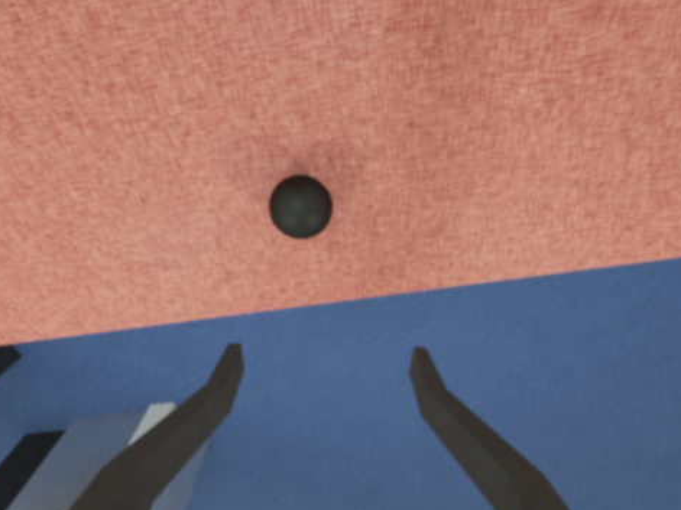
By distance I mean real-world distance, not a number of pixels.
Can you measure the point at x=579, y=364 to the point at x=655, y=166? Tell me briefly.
approx 1.374m
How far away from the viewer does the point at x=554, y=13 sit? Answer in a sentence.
I'd say 0.286m.
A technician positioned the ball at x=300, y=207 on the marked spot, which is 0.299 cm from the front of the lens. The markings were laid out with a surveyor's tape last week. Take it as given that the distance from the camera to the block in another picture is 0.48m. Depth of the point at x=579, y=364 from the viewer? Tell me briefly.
Depth: 1.394m.
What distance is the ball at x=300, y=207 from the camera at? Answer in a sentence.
Roughly 0.299m. The 0.299 cm figure must have the wrong number or unit.
